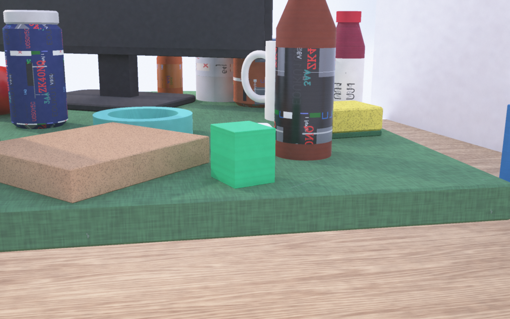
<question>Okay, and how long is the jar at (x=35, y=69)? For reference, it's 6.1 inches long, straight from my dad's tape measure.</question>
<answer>6.1 inches</answer>
